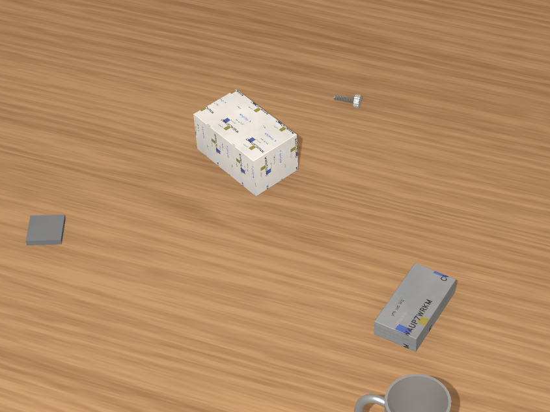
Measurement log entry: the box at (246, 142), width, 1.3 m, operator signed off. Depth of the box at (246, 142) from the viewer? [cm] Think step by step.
1.3 m can't be right, so I'll go by the picture.
True span: about 9.9 cm
Edges: (223, 169), (268, 113)
Span in pixels = sqrt((268 - 223)^2 + (169 - 113)^2) = 72 px
Focal length: about 1350 px
Depth = focal length * true span / span in pixels = 1350 * 9.9 / 72 = 185.6 cm
